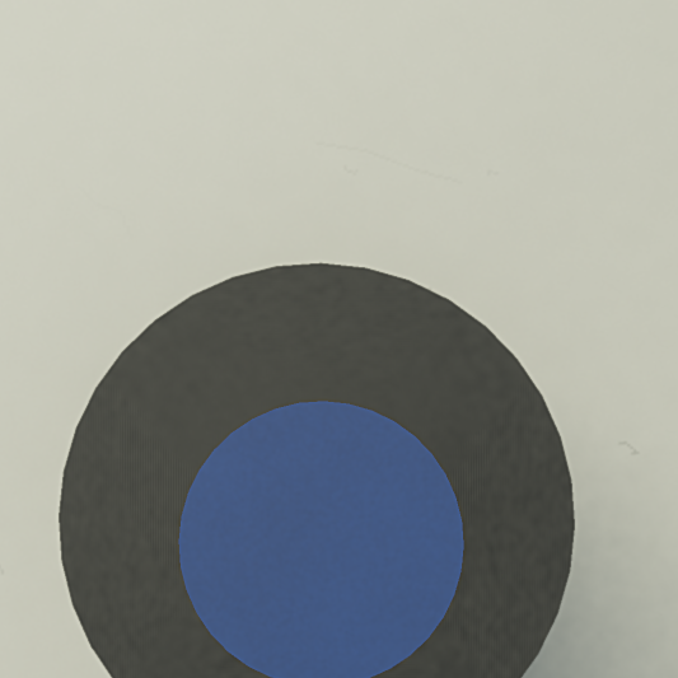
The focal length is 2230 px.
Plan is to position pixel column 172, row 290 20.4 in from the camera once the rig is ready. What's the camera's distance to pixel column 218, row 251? approx. 16.4 in
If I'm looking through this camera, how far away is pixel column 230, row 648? approx. 9.2 in
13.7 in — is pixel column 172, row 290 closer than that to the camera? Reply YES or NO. NO
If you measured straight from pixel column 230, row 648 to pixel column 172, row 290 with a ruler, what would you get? approx. 7.4 in
